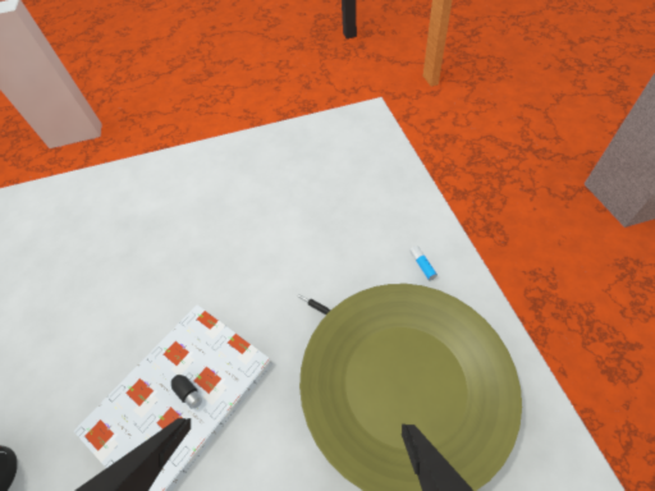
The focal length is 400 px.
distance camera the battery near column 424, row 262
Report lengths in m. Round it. Approximately 0.53 m.
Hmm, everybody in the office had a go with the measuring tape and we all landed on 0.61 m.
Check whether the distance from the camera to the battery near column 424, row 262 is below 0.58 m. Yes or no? No.
